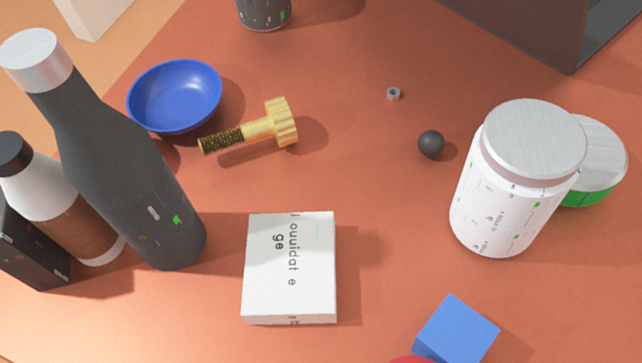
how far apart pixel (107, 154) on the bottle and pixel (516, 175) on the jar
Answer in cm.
25.8

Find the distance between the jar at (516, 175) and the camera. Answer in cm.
30.9

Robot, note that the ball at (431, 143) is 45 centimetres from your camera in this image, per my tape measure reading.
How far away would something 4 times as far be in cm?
180

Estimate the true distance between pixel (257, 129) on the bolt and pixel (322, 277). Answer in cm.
16.3

